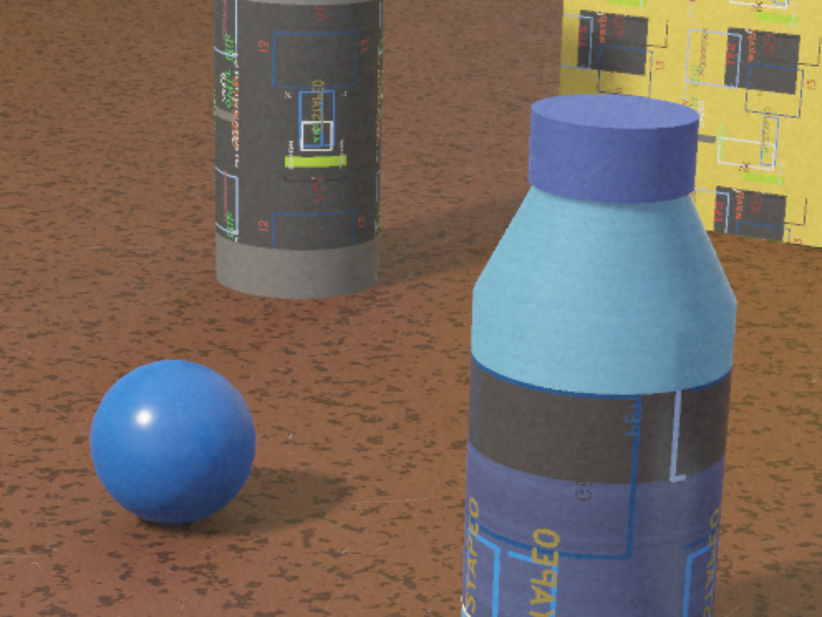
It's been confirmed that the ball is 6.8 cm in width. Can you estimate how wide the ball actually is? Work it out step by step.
Physical span = 6.8 cm (from the question)
No estimate is needed, so the answer is 6.8 cm.
